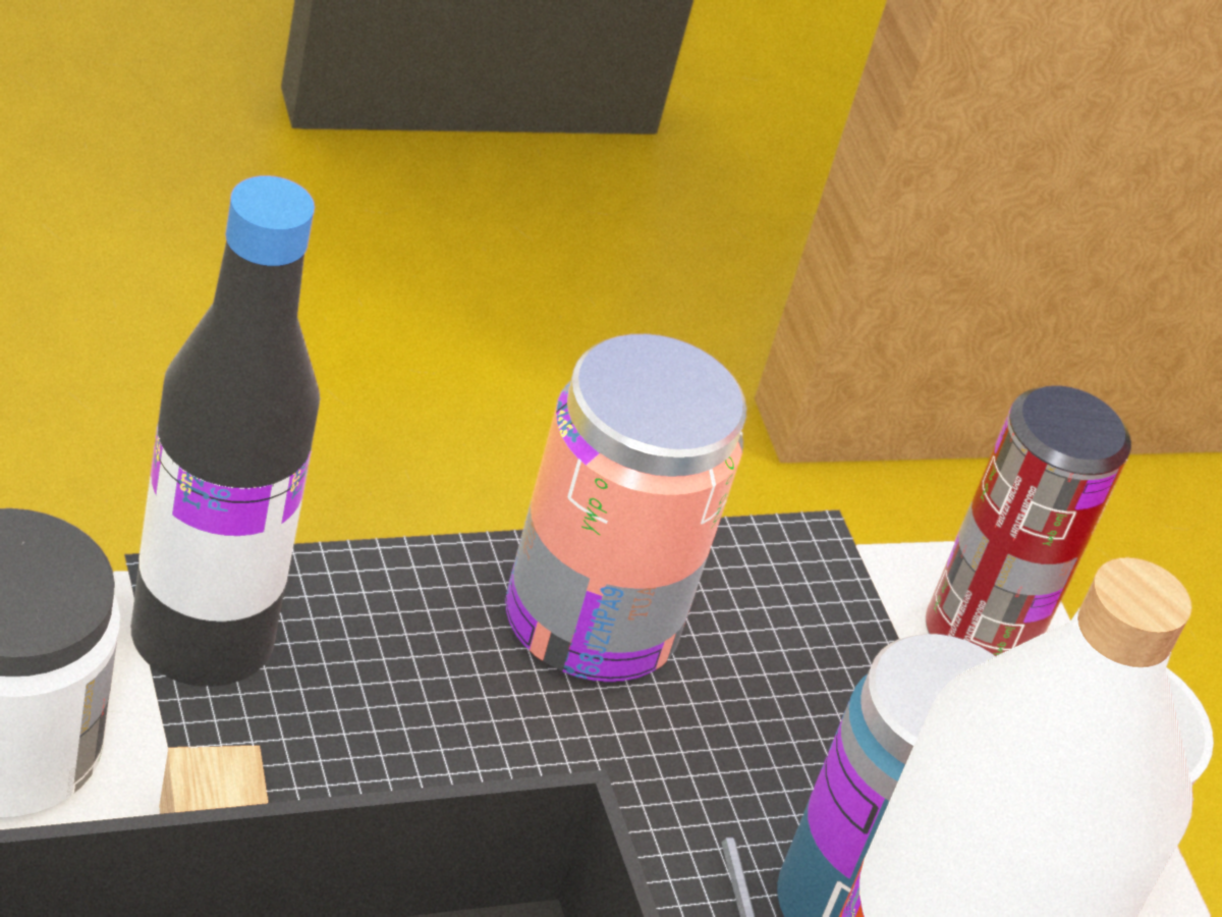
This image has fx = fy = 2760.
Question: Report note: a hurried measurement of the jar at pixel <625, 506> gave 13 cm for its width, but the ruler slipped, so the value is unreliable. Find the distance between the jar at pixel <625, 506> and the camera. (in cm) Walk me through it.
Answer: True span ≈ 7.6 cm
Opposite edges: (537, 478), (713, 537)
Span in pixels = sqrt((713 - 537)^2 + (537 - 478)^2) = 186 px
Depth = focal length * true span / span in pixels = 2760 * 7.6 / 186 = 112.8 cm
